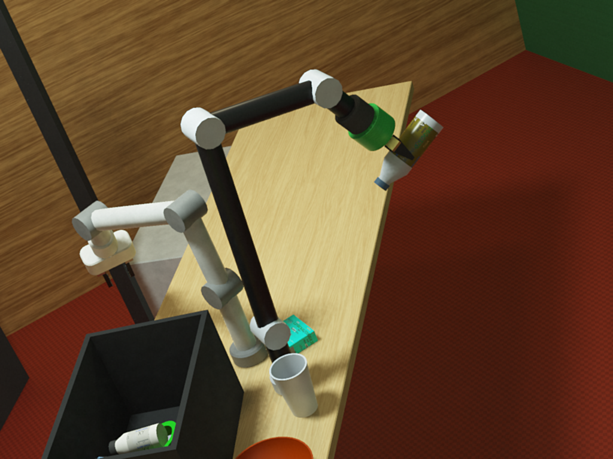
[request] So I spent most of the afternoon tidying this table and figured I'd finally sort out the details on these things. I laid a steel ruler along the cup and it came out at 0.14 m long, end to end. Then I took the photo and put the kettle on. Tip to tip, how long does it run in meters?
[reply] 0.14
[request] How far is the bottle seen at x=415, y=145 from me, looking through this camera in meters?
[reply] 2.51
